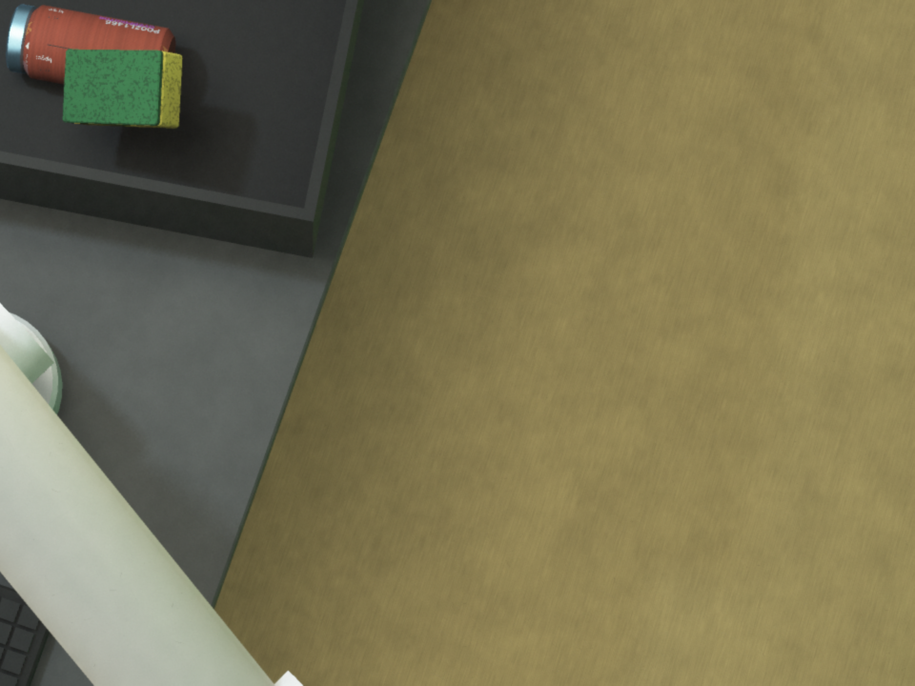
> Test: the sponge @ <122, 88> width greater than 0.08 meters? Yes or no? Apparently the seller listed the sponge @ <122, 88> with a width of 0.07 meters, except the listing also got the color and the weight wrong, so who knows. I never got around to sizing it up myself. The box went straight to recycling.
No.
